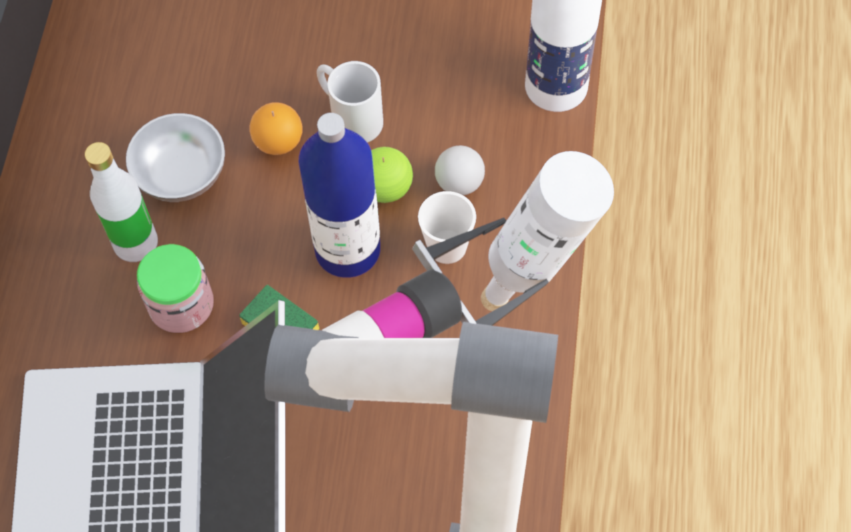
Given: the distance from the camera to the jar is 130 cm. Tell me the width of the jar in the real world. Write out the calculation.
Depth ≈ 130.0 cm, as given
Endpoints: (142, 299), (206, 277)
Apparent size = √((206 − 142)² + (299 − 277)²) = 68 px
Focal length ≈ 1430 px
Real size = depth × apparent size ÷ focal length = 130.0 × 68 ÷ 1430 = 6.2 cm
